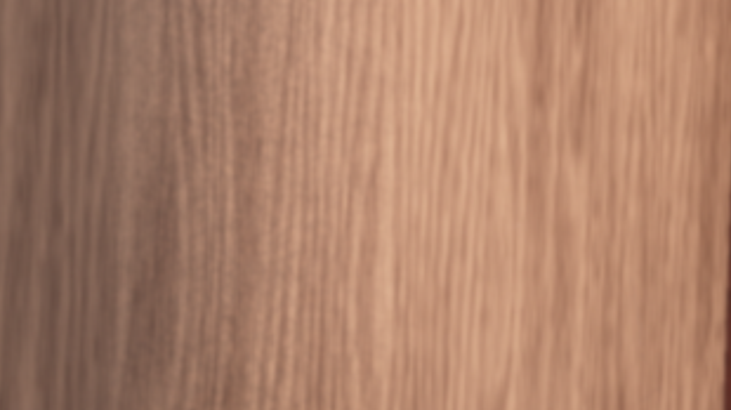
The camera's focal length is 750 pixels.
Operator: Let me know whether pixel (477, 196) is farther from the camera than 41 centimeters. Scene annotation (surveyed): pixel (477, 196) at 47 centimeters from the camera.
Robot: Yep.
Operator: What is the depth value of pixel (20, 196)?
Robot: That's 39 centimeters.
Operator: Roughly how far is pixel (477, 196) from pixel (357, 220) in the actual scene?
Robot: It comes to 8 centimeters.
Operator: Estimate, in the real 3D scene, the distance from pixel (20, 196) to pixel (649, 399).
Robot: Straight line: 42 centimeters.
